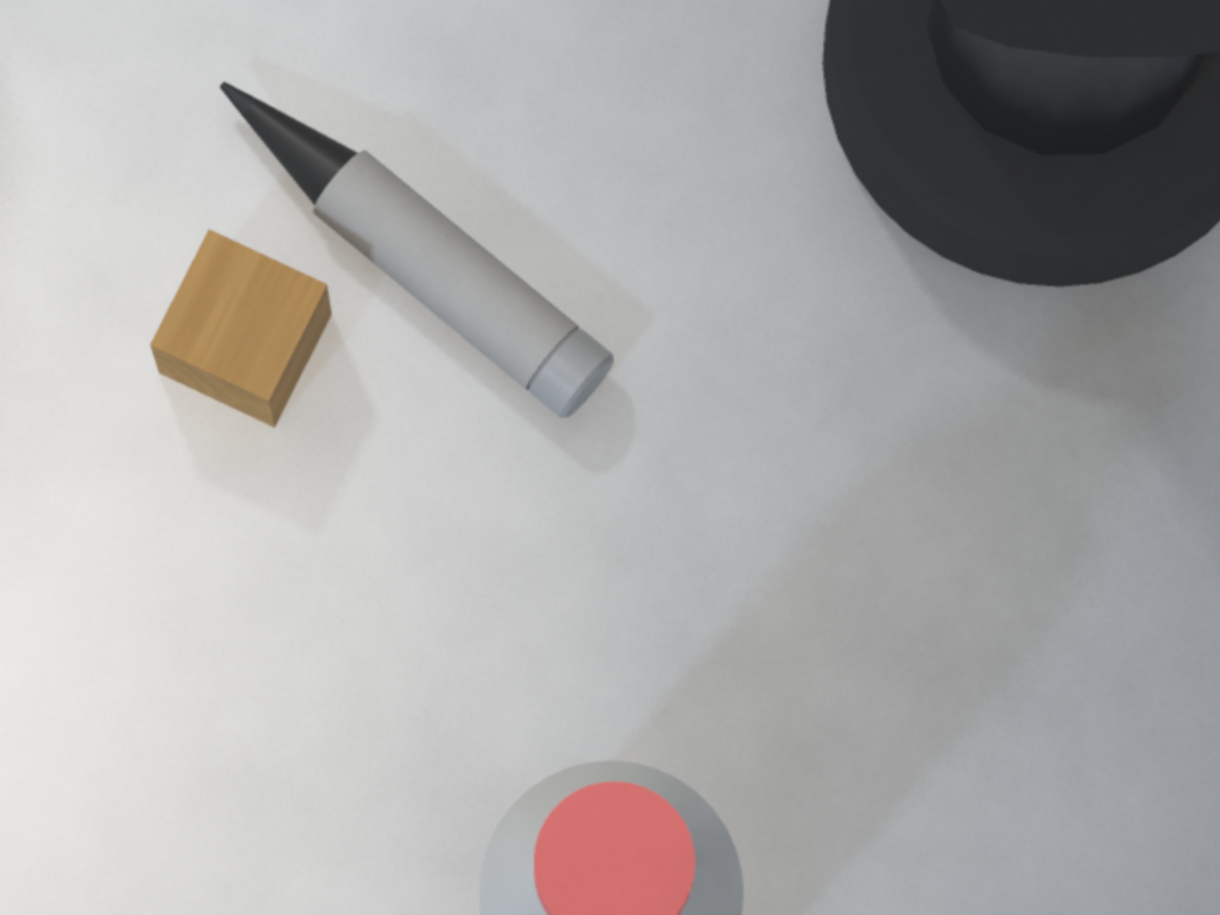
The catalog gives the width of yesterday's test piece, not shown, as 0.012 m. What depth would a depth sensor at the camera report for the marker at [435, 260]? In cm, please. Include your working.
Physical size ~ 1.7 cm
Endpoints: (382, 268), (432, 207)
Size in the image = sqrt((432 - 382)**2 + (268 - 207)**2) = 79 px
Focal length ~ 5470 px
Distance from the camera = focal length * physical size / size in the image = 5470 * 1.7 / 79 = 117.7 cm
